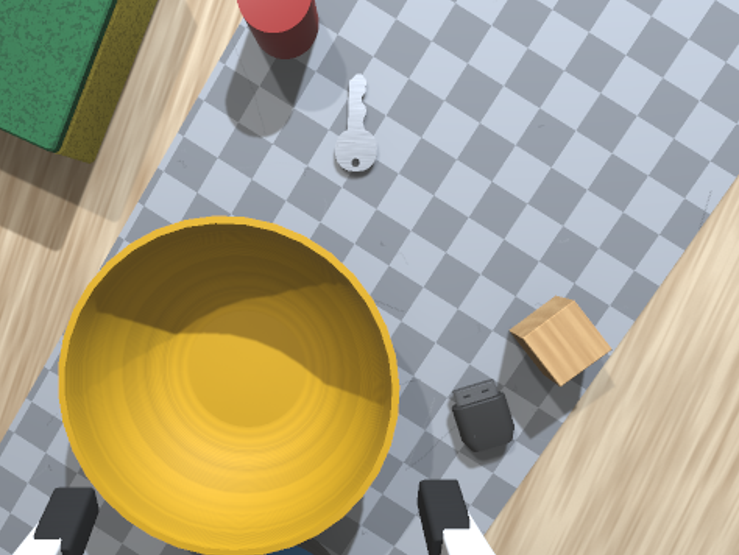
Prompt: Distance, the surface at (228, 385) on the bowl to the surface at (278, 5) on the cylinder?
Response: ~6.8 inches.

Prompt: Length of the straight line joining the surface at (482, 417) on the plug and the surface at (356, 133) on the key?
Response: ~5.7 inches.

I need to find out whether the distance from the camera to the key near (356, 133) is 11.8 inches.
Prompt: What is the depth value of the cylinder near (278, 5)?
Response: ~10 inches.

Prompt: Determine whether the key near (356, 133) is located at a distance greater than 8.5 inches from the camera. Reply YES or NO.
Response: YES.

